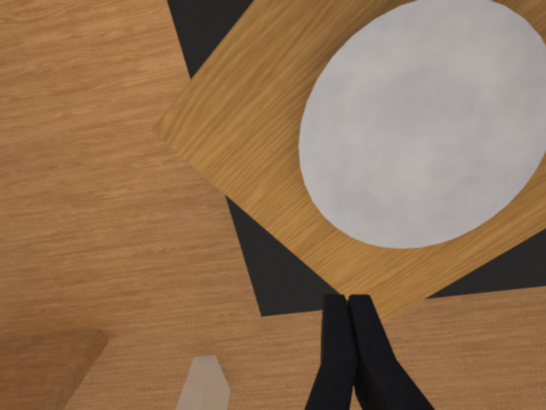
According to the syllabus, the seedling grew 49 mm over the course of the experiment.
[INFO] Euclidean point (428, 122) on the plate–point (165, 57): 1044 mm
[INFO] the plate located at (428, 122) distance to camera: 282 mm
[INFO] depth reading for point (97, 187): 1311 mm
